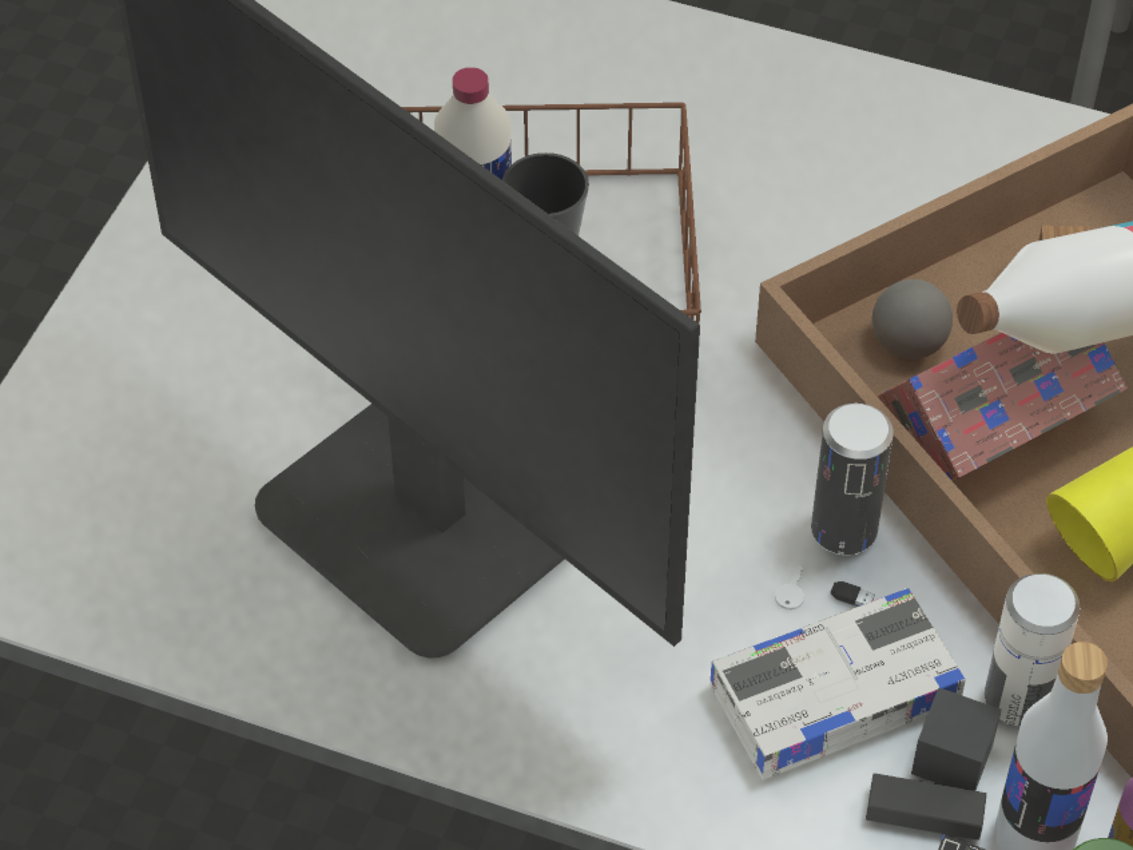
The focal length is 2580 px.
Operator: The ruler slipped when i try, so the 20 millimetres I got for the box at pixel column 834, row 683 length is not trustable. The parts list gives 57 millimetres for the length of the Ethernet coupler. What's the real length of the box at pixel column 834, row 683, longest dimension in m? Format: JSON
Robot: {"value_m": 0.17}
